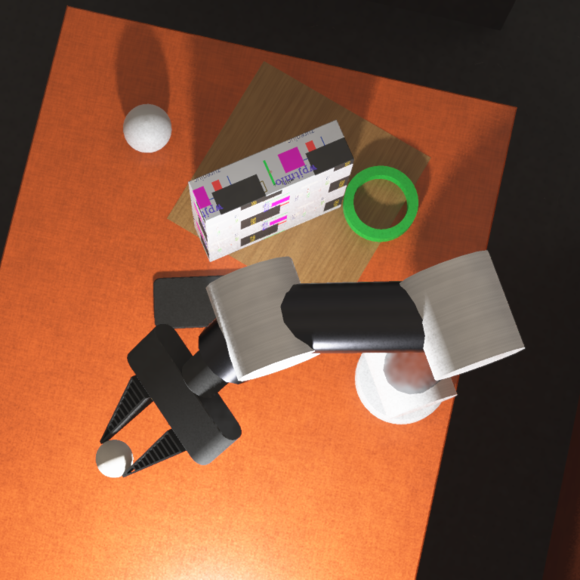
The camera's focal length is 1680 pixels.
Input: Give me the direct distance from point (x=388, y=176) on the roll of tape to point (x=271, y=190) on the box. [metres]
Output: 0.32
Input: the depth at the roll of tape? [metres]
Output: 2.3
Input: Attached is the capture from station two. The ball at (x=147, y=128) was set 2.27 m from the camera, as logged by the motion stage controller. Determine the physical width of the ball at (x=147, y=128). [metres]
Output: 0.06
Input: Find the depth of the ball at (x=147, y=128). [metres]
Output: 2.27
